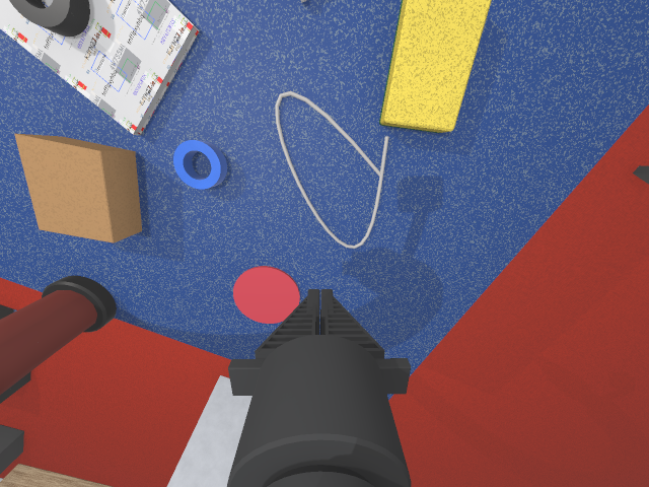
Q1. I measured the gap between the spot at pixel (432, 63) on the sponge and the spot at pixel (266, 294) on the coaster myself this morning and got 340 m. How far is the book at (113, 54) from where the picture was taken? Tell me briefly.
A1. Depth: 235 mm.

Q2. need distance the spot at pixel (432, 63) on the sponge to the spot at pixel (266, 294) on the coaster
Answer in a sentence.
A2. About 336 mm, going by the photo. Is 340 m a typo?

